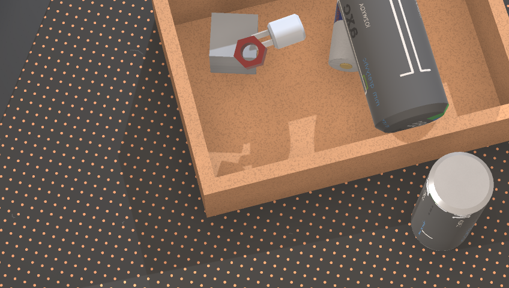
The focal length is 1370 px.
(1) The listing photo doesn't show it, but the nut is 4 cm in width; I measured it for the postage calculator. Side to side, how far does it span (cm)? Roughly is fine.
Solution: It's 4 cm, as stated.
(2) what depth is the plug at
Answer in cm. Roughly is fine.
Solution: It's 154 cm away.
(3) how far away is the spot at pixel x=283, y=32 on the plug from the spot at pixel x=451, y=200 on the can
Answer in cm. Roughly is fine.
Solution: It comes to 29 cm.
